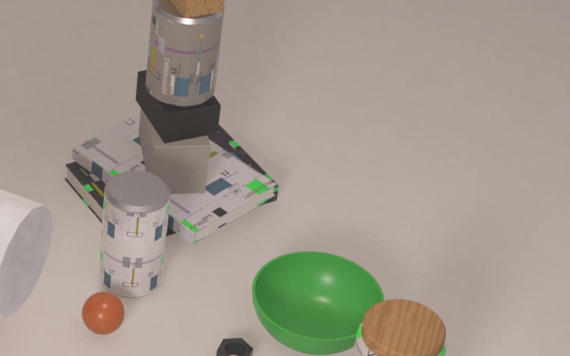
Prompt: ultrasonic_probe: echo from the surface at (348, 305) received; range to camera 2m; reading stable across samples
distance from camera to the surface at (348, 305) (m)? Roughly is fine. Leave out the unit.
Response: 2

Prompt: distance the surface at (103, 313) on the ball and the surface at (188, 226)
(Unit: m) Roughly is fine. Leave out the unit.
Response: 0.2

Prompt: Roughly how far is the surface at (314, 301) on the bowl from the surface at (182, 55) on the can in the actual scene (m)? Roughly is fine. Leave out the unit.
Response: 0.3

